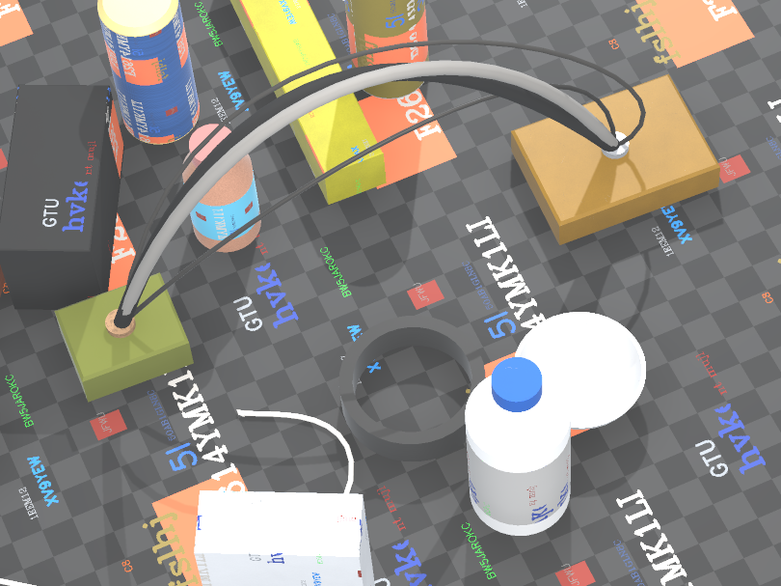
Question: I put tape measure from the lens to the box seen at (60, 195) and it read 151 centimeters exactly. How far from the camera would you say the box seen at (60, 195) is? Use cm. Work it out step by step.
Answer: Depth = 151.0 cm (given)
There's nothing to calculate: the depth is 151.0 cm.
